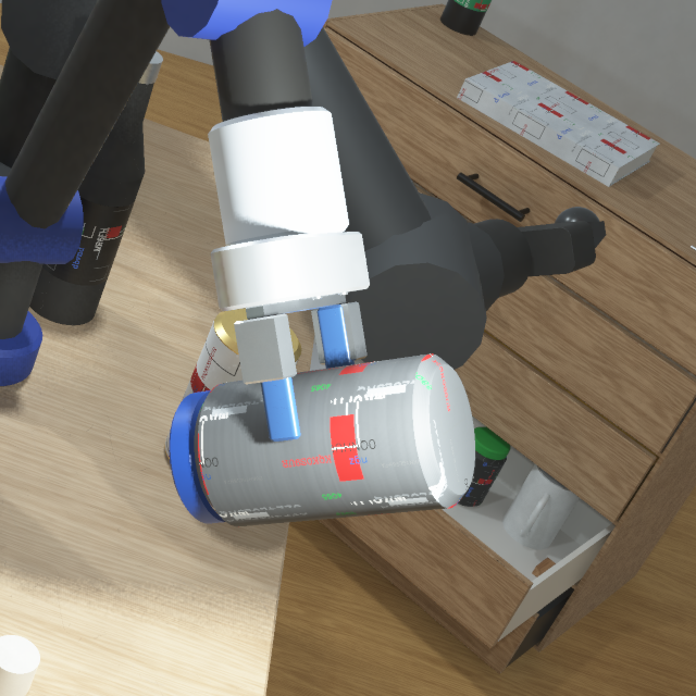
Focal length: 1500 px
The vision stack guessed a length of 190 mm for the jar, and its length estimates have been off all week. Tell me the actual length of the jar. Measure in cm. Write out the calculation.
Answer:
Distance ≈ 76.6 cm
Edge pixels: (170, 455), (473, 428)
Size in the image = √((473 − 170)² + (455 − 428)²) = 304 px
Physical size = distance × size in the image ÷ focal length = 76.6 × 304 ÷ 1500 = 15.5 cm
